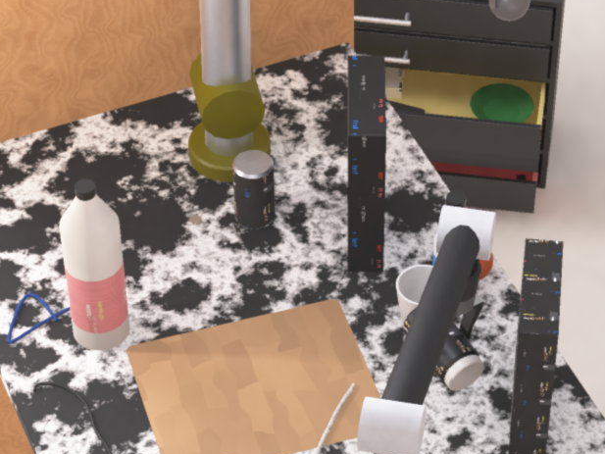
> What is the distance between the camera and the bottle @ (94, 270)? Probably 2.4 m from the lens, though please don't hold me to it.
3.23 m
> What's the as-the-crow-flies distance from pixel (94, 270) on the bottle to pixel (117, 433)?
0.25 m
